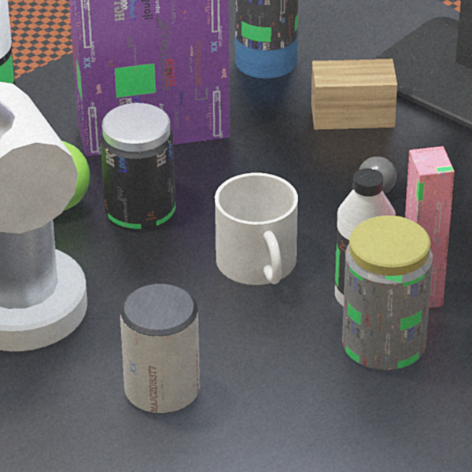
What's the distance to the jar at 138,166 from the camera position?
2.03 m
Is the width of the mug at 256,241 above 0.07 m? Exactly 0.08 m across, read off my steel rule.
yes
